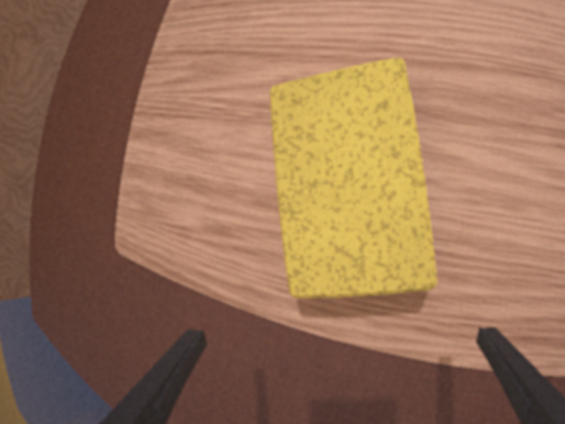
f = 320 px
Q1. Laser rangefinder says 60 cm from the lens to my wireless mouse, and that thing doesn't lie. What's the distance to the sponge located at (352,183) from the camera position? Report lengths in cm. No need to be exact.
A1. approx. 14 cm

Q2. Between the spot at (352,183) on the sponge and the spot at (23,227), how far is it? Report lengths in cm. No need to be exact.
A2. approx. 55 cm

